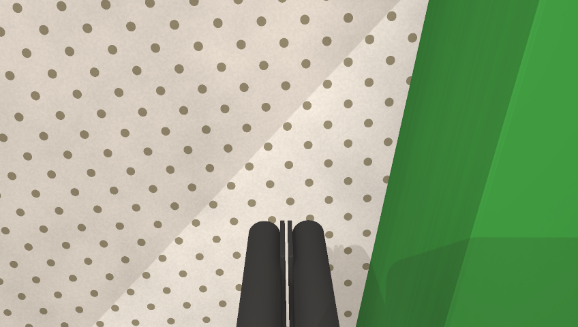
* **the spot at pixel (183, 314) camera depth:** 18.1 centimetres.
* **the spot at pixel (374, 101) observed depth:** 15.7 centimetres.
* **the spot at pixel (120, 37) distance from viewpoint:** 14.9 centimetres.
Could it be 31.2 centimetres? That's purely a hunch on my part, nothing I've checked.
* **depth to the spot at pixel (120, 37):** 14.9 centimetres.
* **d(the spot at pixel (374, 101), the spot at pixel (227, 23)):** 5.4 centimetres.
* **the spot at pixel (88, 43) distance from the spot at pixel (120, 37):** 1.1 centimetres.
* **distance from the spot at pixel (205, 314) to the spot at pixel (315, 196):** 6.4 centimetres.
